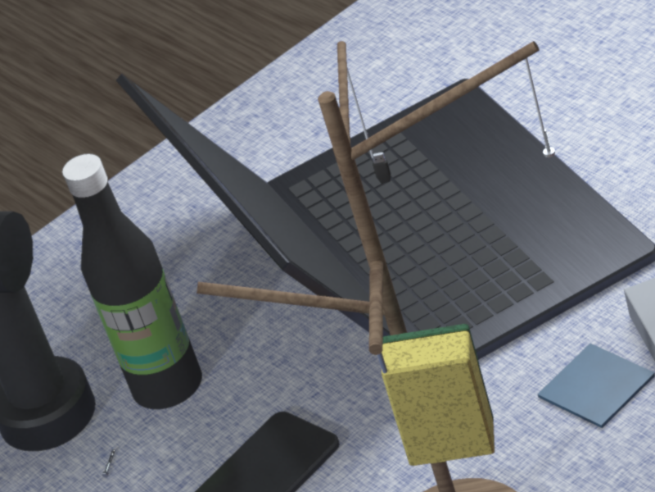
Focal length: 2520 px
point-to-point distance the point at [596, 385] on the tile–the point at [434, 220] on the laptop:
0.8 ft.
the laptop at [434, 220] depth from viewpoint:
6.9 ft.
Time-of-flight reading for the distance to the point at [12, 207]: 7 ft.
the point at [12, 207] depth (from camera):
7 ft.
